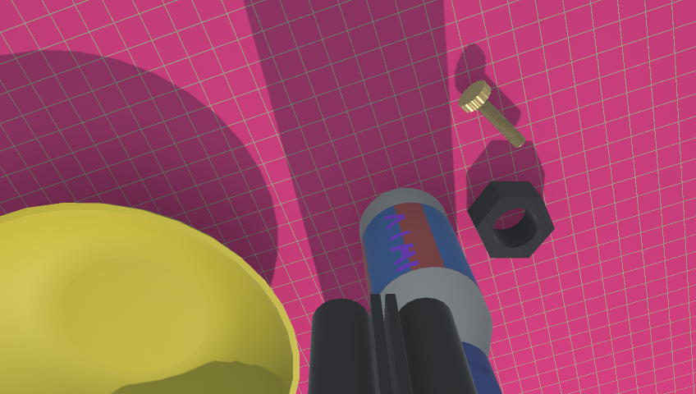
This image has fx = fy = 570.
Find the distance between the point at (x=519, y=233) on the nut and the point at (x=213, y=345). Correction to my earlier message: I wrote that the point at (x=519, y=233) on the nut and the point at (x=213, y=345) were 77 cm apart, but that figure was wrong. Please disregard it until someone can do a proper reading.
16.5 cm.
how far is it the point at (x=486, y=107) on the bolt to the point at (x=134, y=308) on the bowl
19.5 cm.
